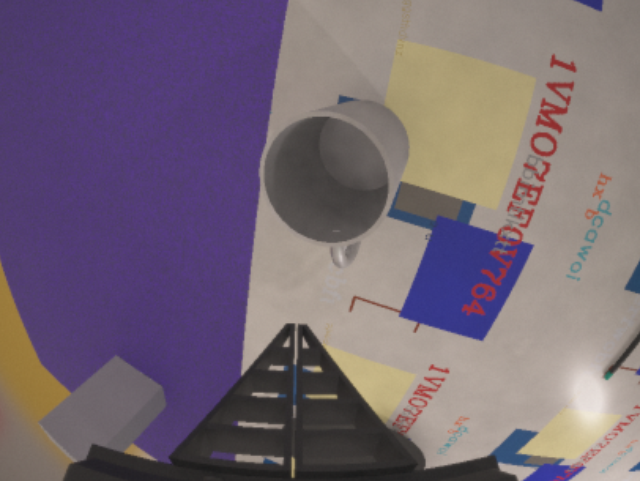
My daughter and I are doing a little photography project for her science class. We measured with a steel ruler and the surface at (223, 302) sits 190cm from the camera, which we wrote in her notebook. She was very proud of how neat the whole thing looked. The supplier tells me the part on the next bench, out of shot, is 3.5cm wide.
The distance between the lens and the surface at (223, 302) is 190cm.
